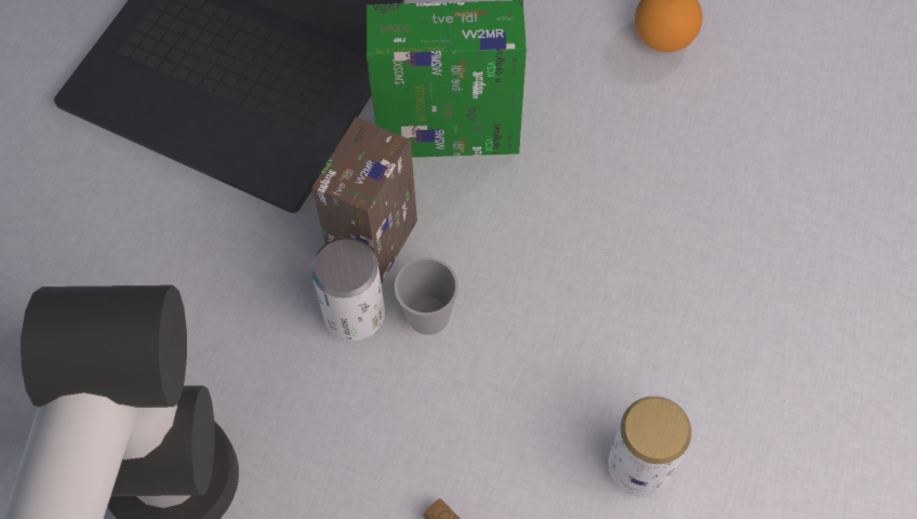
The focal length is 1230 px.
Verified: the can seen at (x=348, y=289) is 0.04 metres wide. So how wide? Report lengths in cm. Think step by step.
Physical size = 4.0 cm (given)
There's nothing to calculate: the width is 4.0 cm.
